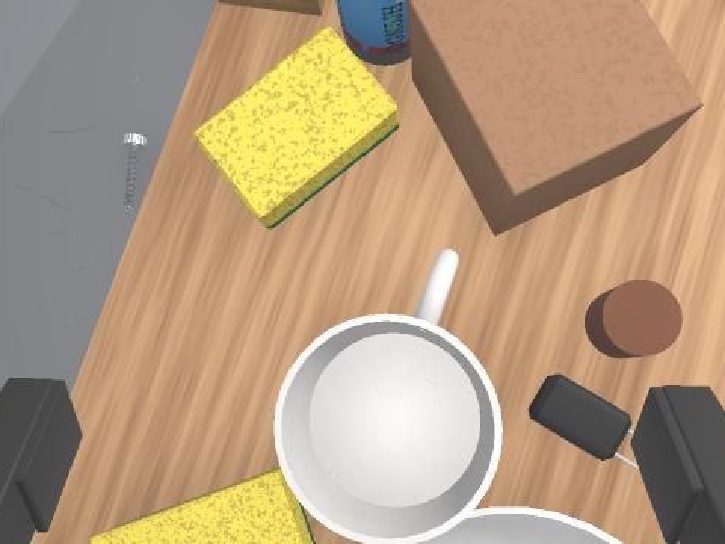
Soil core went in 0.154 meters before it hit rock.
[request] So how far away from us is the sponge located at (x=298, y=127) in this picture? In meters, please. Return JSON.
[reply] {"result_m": 0.374}
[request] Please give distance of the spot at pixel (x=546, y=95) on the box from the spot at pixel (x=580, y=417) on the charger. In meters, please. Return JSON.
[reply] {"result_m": 0.147}
